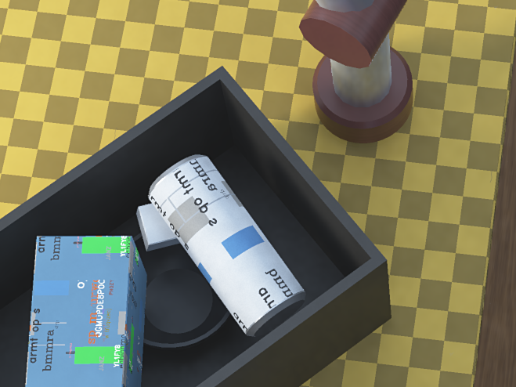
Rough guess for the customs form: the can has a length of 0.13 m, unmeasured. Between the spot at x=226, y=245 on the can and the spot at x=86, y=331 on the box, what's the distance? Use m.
0.12 m
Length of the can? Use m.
0.14 m
